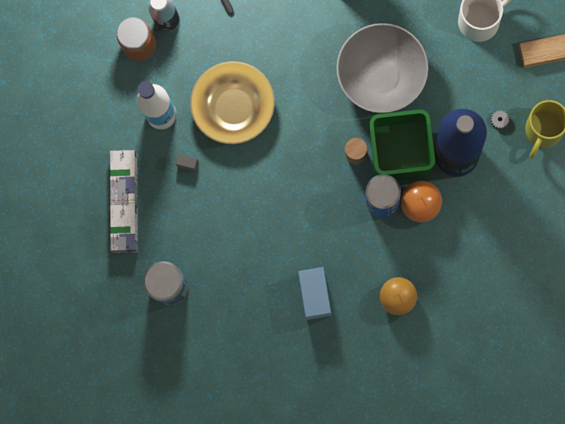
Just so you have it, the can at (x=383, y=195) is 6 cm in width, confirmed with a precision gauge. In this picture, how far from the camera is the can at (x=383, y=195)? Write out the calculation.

Real size ≈ 6.0 cm (given)
Endpoints: (366, 195), (399, 195)
Size in the image = 399 - 366 = 33 px
Focal length ≈ 1660 px
Depth = focal length · real size / size in the image = 1660 · 6.0 / 33 = 301.8 cm
